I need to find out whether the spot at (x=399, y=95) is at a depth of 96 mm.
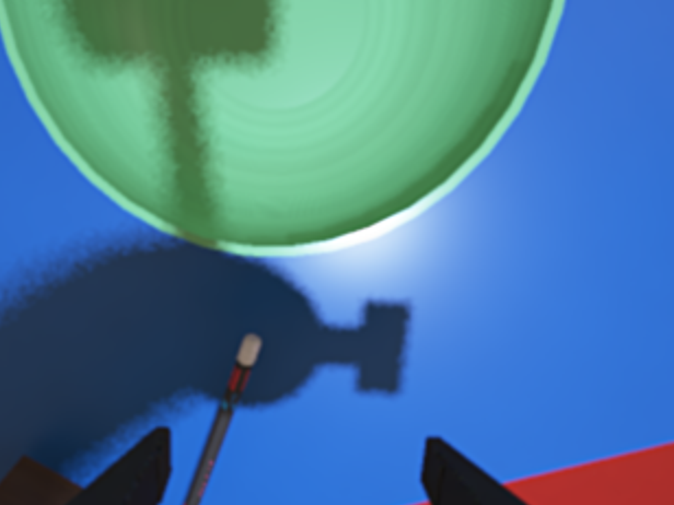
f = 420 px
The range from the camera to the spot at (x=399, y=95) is 166 mm.
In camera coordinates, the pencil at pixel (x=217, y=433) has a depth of 199 mm.
